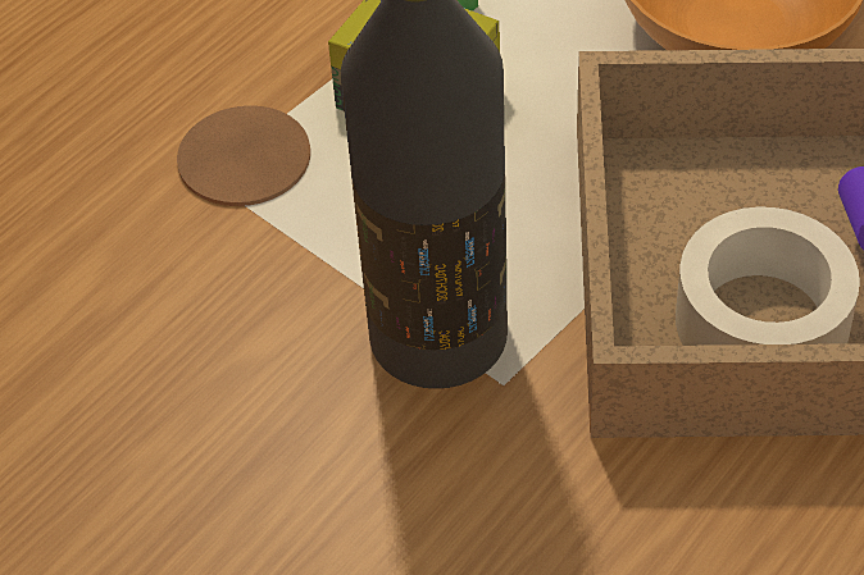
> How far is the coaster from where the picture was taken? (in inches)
49
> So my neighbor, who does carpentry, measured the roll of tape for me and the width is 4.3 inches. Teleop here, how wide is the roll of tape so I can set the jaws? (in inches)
4.3
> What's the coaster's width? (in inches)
3.6
